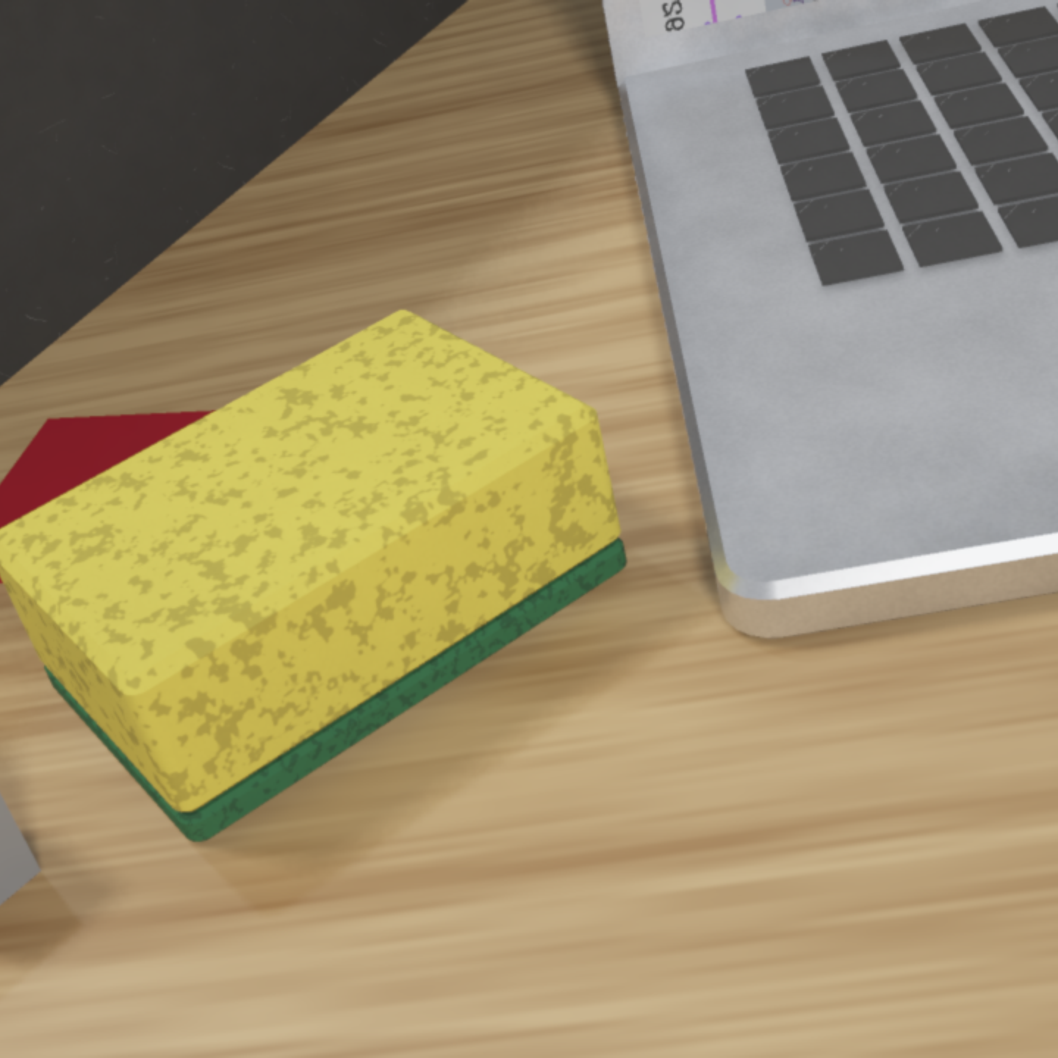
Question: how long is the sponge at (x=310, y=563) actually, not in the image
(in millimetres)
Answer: 99 mm.

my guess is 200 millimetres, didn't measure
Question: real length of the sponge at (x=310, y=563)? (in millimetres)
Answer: 99 mm.

